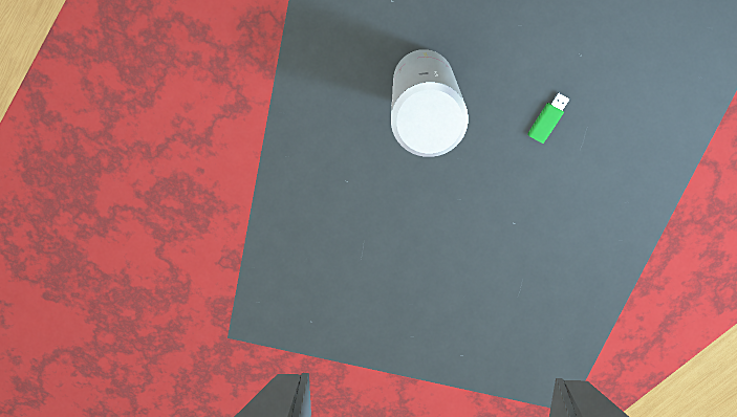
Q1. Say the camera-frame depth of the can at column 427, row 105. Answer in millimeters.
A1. 382 mm

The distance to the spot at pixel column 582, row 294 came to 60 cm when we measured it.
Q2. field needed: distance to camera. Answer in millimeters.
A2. 600 mm

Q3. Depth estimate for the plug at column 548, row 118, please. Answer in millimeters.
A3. 513 mm

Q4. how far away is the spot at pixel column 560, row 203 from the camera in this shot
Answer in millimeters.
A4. 557 mm

